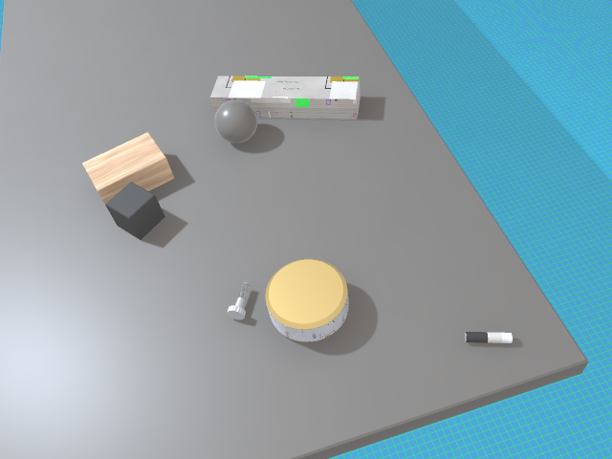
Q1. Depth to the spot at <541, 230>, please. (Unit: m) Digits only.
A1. 1.663

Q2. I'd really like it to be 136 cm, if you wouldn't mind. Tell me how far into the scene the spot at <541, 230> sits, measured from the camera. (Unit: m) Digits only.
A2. 1.663

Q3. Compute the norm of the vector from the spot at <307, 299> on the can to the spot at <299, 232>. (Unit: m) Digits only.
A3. 0.12

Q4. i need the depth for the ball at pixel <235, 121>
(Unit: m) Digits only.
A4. 0.761

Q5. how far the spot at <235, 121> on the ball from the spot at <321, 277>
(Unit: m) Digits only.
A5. 0.262

